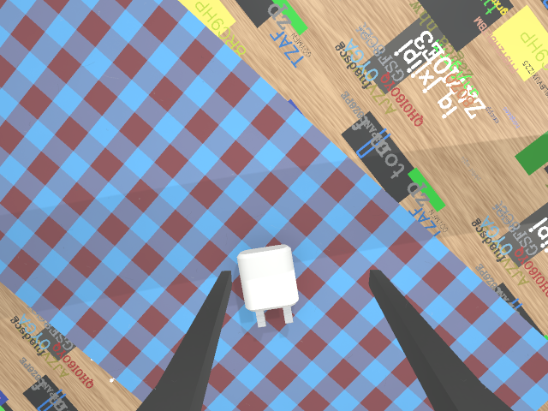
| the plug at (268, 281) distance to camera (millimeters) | 219 |
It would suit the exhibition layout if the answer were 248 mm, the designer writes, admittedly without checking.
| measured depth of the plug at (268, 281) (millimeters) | 219 |
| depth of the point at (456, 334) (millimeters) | 240 |
